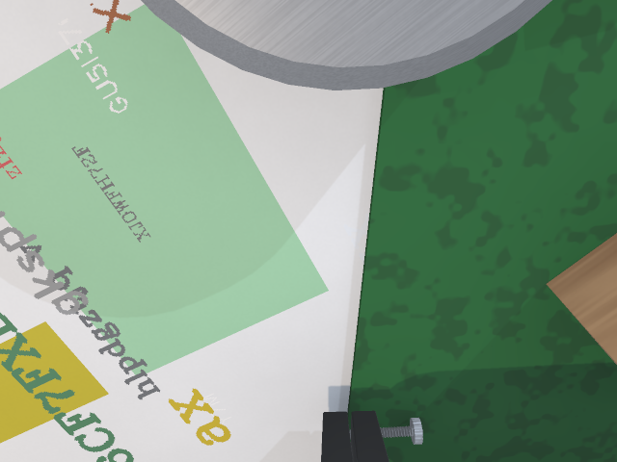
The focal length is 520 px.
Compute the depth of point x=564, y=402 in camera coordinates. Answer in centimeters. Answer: 15.2cm
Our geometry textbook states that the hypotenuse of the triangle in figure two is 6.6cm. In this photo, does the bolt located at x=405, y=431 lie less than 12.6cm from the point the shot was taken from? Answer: No
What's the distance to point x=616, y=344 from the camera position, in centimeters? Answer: 10.9cm
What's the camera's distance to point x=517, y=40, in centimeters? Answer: 11cm
